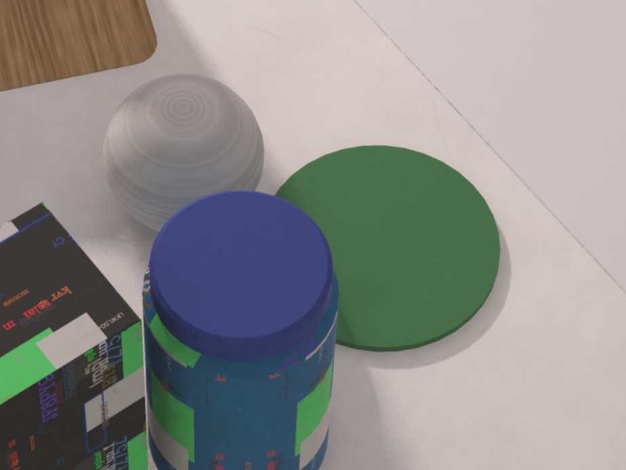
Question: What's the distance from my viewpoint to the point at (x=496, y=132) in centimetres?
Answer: Roughly 215.4cm.

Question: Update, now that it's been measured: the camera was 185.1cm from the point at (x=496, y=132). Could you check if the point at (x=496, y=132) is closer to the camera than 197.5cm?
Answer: Yes.

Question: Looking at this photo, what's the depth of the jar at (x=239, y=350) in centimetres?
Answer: Roughly 79cm.

